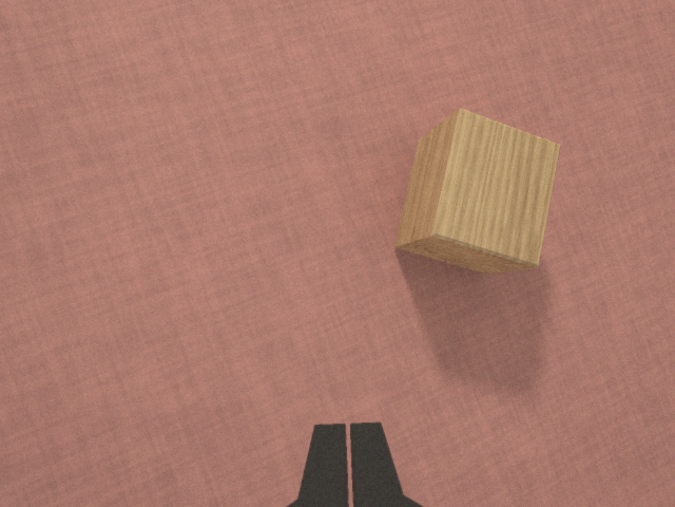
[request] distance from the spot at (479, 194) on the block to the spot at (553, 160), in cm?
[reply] ~4.1 centimetres.
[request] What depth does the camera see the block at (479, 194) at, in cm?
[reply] ~21.1 centimetres.
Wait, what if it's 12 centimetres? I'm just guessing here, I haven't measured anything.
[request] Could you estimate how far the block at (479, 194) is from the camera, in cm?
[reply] ~21.1 centimetres.
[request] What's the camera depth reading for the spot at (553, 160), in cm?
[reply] ~22.1 centimetres.
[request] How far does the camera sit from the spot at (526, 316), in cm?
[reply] ~26.4 centimetres.
